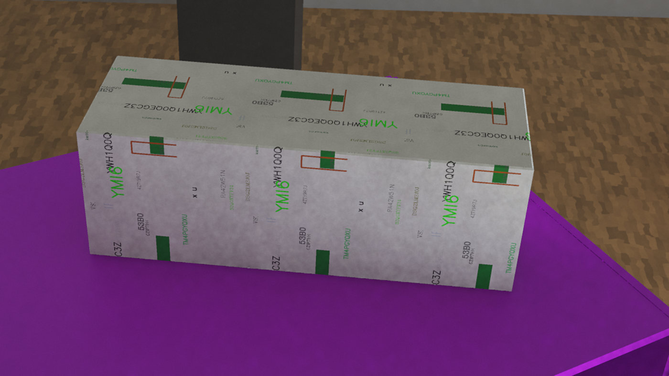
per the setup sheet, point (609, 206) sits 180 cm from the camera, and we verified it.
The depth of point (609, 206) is 180 cm.
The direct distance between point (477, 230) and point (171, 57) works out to 185 cm.
